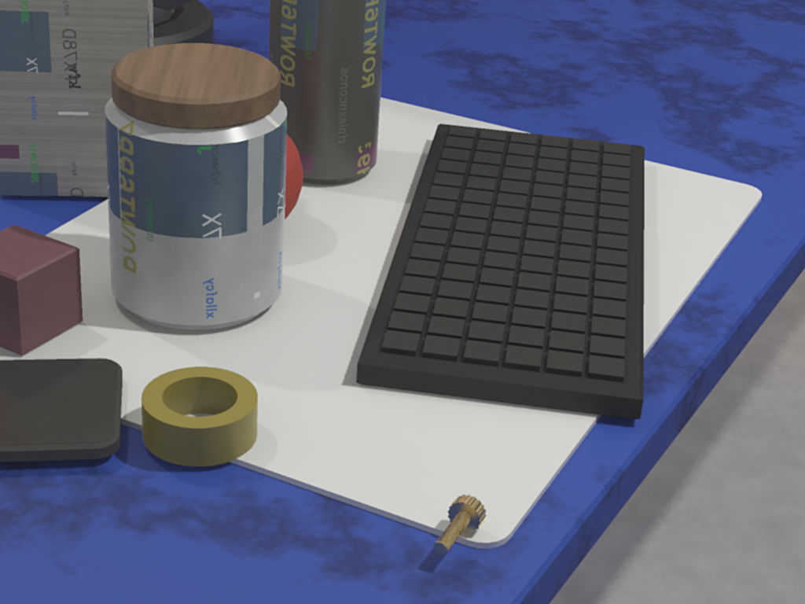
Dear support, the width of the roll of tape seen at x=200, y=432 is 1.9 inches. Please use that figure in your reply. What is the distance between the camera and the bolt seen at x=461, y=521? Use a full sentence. The camera is separated from the bolt seen at x=461, y=521 by 23.4 inches.
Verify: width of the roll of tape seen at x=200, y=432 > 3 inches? No
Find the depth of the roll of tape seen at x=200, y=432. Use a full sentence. The camera sees the roll of tape seen at x=200, y=432 at a depth of 24.6 inches.
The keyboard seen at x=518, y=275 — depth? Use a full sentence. The range from the camera to the keyboard seen at x=518, y=275 is 30.4 inches.
